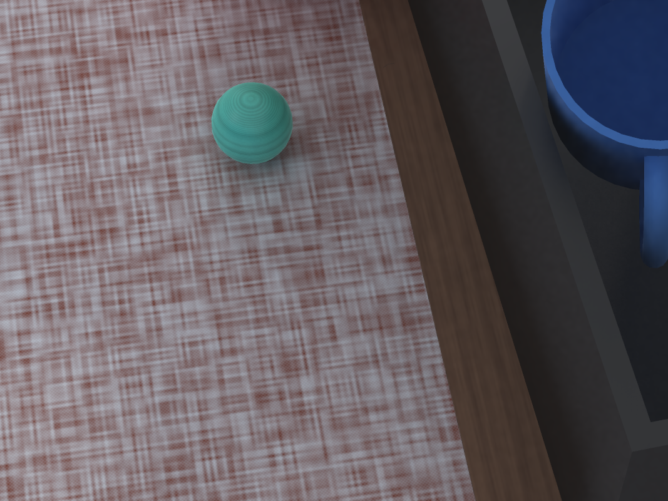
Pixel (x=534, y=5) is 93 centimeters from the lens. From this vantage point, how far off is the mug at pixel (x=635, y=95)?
about 84 centimeters
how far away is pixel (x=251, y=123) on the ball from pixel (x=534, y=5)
about 15 centimeters
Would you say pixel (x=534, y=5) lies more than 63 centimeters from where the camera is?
yes
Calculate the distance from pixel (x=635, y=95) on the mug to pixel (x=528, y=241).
about 10 centimeters
